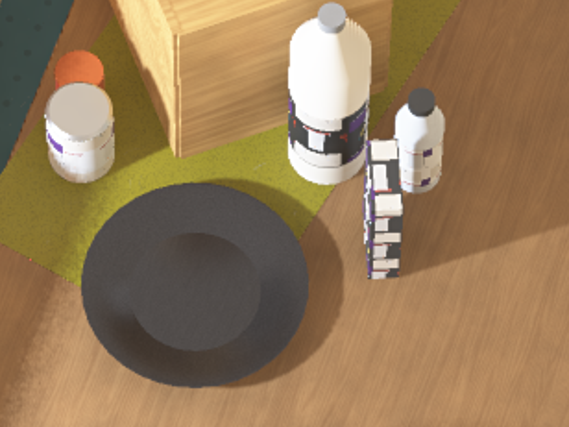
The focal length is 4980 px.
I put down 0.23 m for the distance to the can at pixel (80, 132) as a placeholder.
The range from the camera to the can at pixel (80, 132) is 5.45 m.
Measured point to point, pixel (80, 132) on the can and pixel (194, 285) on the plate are 0.21 m apart.
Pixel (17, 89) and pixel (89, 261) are 1.13 m apart.
